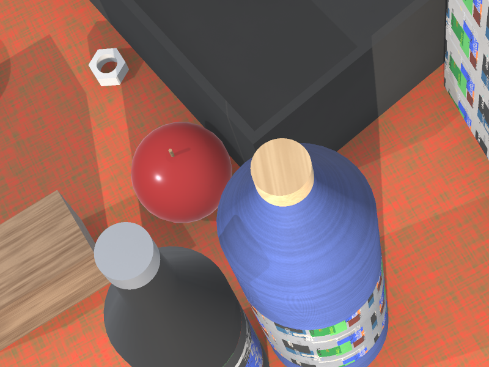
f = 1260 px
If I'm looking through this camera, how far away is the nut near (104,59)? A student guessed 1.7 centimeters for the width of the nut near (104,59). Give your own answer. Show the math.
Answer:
Physical span ≈ 2.5 cm
Endpoints: (94, 75), (122, 58)
Apparent span = √((122 − 94)² + (75 − 58)²) = 33 px
Depth = focal length × physical span ÷ apparent span = 1260 × 2.5 ÷ 33 = 95.5 cm
